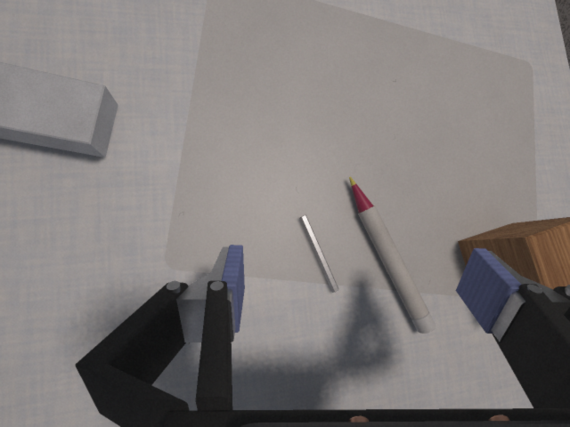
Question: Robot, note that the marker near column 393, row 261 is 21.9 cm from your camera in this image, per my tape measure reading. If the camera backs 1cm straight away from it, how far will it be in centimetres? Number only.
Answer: 22.9

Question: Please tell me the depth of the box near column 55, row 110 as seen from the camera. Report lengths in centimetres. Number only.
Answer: 17.3

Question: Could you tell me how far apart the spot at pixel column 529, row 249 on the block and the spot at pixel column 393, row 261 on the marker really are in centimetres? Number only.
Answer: 8.2

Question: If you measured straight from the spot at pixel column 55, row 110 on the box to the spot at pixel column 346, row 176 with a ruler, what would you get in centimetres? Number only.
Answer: 19.1

